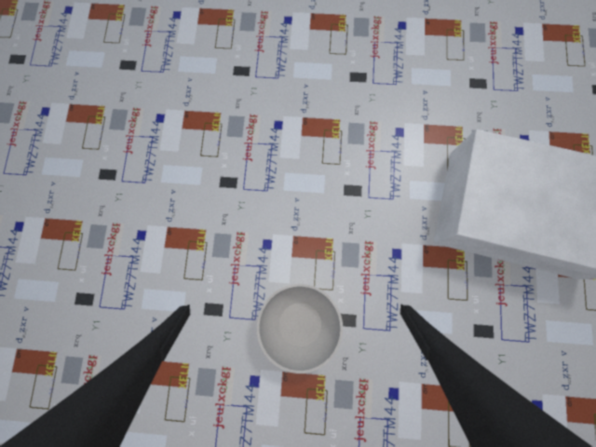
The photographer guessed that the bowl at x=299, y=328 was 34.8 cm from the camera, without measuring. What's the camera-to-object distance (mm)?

around 435 millimeters

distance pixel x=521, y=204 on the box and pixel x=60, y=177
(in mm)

around 595 millimeters

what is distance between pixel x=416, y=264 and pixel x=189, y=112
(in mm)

around 382 millimeters

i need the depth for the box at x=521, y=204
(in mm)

around 386 millimeters

